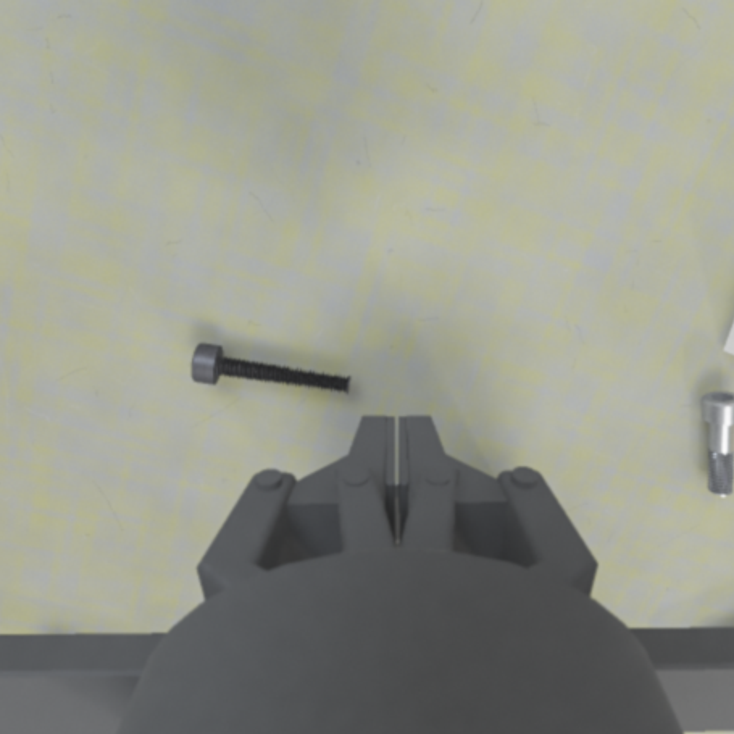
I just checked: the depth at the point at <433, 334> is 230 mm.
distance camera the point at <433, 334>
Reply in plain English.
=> 230 mm from the camera.
